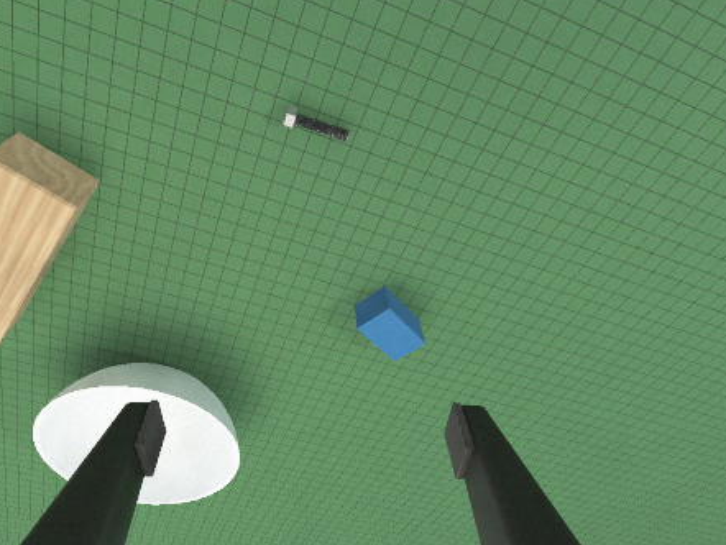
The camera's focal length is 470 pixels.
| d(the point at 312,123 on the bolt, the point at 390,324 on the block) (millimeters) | 121 |
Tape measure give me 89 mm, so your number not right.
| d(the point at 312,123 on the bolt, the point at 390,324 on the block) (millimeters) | 89 |
